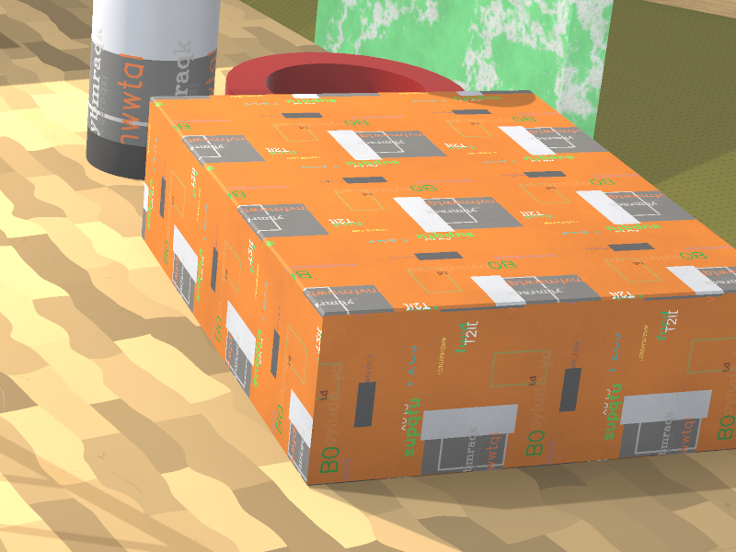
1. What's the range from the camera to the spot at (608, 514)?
65.8 centimeters
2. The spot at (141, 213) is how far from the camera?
85.7 centimeters
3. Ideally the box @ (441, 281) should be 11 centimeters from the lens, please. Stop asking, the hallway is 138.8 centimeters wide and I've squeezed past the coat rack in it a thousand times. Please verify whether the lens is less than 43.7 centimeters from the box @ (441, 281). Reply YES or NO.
NO
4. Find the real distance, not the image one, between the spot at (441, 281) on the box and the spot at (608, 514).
9 centimeters
